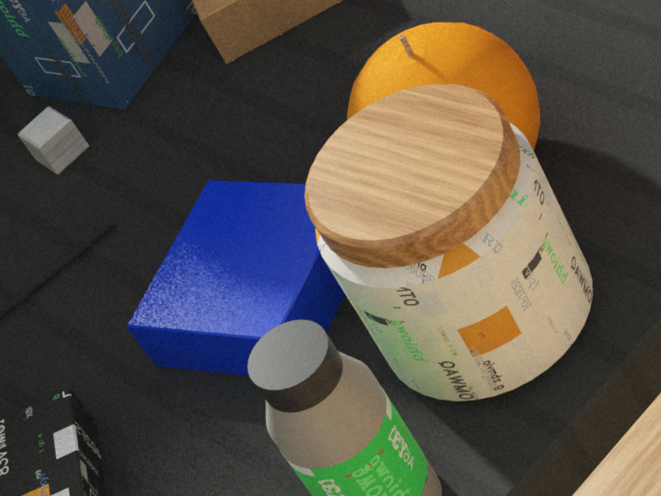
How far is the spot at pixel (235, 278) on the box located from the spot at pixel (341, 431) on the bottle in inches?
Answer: 6 in.
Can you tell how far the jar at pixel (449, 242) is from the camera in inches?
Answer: 26 in.
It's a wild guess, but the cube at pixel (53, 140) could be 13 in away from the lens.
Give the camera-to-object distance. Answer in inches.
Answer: 36 in.
